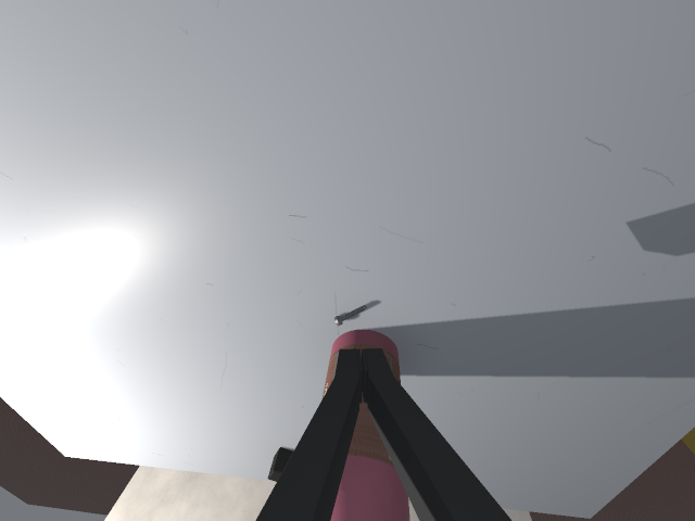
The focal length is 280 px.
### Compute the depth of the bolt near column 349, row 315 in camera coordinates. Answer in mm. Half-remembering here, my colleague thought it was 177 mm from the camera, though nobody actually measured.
Around 209 mm.

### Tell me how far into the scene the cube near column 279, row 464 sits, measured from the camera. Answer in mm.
Around 321 mm.

